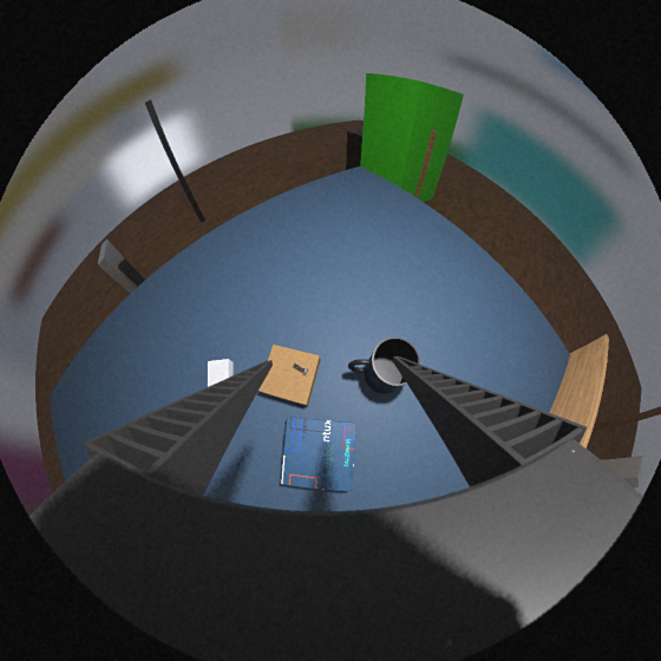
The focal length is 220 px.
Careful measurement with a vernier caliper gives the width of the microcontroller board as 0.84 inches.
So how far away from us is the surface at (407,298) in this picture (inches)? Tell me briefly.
It's roughly 20.4 inches from the lens.

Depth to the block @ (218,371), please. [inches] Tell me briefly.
That's 16.7 inches.

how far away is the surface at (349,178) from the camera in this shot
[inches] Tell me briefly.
Depth: 29.5 inches.

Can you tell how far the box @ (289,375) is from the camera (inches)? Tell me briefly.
Its depth is about 16.3 inches.

